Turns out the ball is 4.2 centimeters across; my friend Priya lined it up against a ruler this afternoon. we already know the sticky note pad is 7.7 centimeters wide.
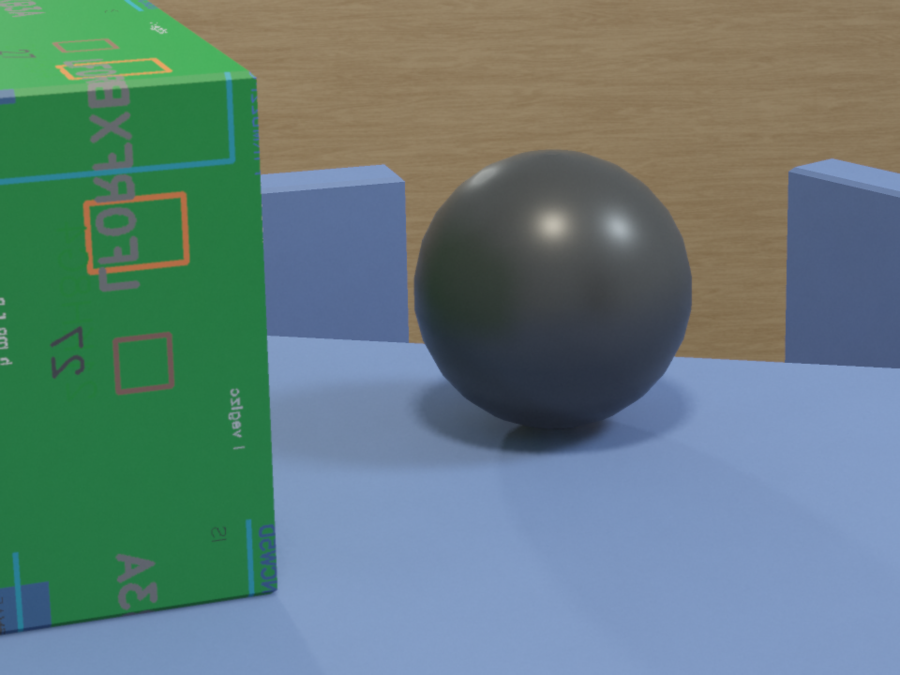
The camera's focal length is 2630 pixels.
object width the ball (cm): 4.2
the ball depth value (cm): 38.7
